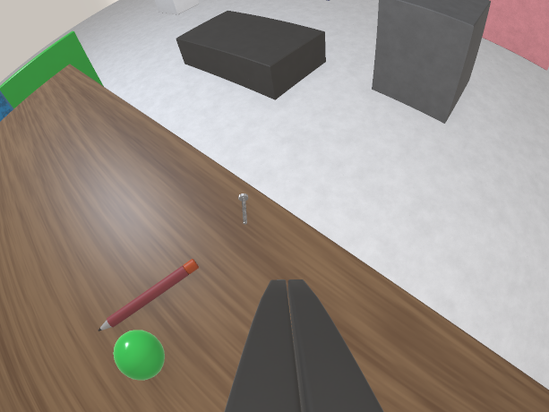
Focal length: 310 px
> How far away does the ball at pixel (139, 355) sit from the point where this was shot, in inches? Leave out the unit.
7.8
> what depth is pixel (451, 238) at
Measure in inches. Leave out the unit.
38.5
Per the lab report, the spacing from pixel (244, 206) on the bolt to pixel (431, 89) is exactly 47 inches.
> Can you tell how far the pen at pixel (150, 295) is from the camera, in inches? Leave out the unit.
9.4
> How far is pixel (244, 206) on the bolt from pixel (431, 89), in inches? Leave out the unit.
47
